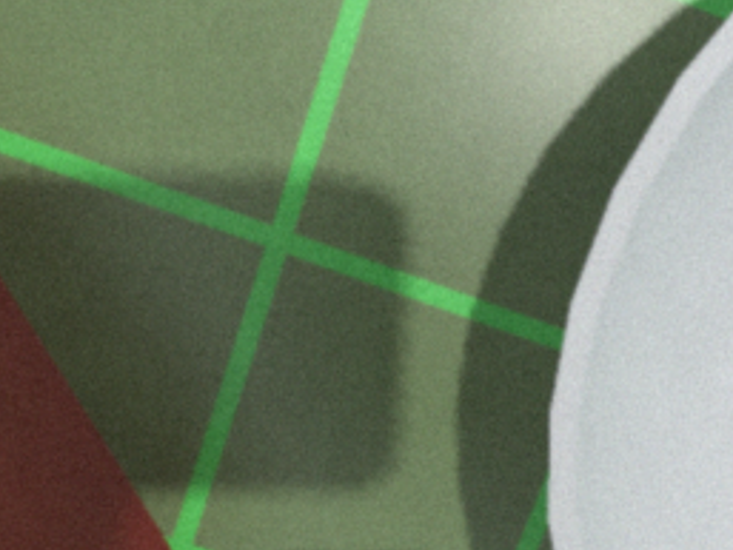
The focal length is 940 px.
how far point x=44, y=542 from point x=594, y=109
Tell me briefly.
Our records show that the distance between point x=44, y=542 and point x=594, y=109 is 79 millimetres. Straight-line distance, point x=44, y=542 to point x=594, y=109: 79 millimetres.
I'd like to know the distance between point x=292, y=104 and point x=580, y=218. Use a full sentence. As the crow flies, point x=292, y=104 to point x=580, y=218 is 37 millimetres.
